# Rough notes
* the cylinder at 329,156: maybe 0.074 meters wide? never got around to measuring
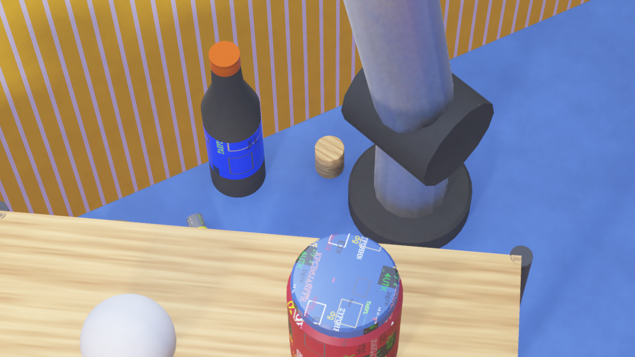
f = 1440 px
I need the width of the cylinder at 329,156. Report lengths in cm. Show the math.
Distance ~ 153.6 cm
Edges: (315, 156), (344, 156)
Size in the image = 344 - 315 = 29 px
Actual size = distance * size in the image / focal length = 153.6 * 29 / 1440 = 3.1 cm
